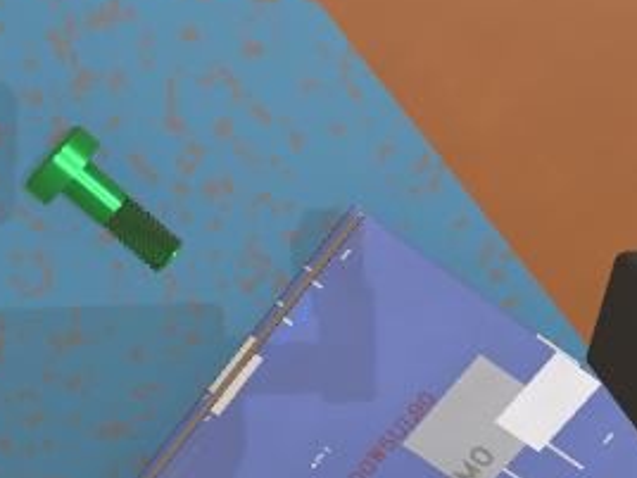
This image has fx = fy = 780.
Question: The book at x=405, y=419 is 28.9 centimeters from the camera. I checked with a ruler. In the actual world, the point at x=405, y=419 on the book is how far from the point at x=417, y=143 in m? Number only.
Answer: 0.095

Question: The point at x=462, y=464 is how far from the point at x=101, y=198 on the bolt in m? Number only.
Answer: 0.158

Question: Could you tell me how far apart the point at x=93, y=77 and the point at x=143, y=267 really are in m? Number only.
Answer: 0.069

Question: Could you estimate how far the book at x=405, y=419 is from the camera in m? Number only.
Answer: 0.289

